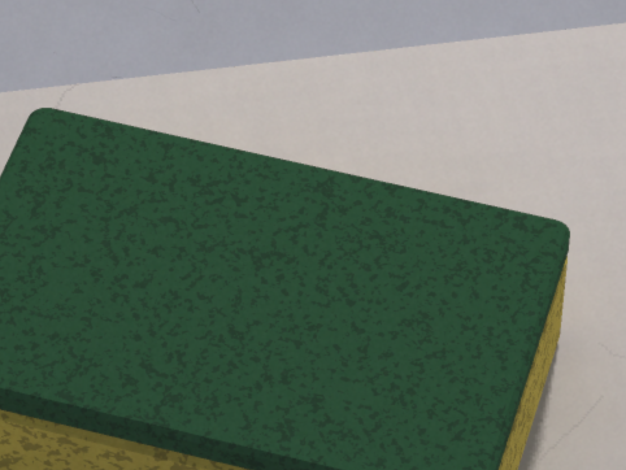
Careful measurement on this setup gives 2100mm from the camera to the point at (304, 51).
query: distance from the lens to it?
The point at (304, 51) sits 2100mm from the camera.
